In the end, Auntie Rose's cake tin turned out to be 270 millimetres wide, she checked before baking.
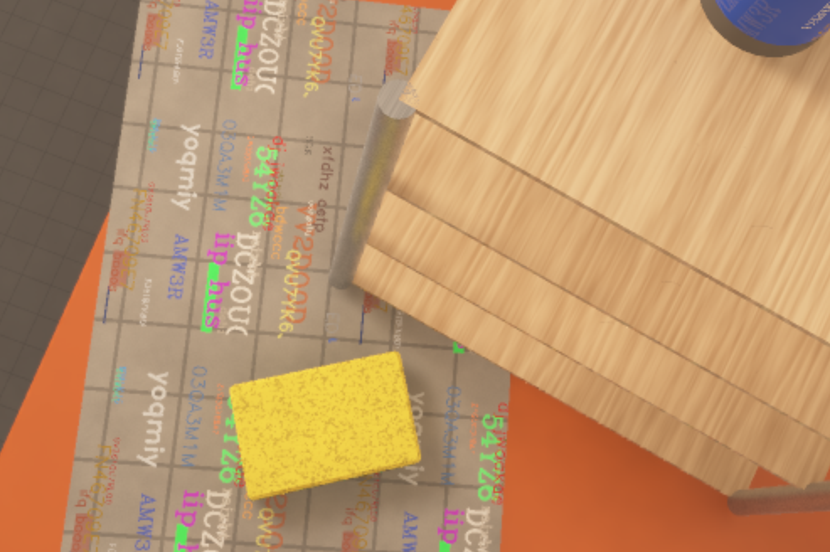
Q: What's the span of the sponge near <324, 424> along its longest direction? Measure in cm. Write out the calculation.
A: Distance ≈ 89.4 cm
Opposite edges: (240, 443), (410, 407)
Apparent size = √((410 - 240)² + (443 - 407)²) = 174 px
Focal length ≈ 1500 px
Physical size = distance × apparent size / focal length = 89.4 × 174 / 1500 = 10.4 cm
